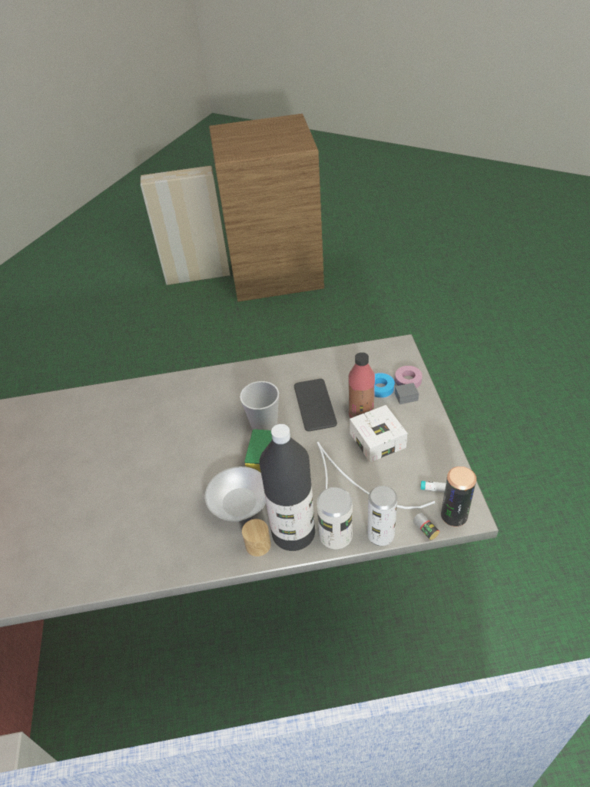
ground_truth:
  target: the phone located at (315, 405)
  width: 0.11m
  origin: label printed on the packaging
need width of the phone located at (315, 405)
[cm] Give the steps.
Actual size = 11.0 cm, as given
Answer: 11.0 cm
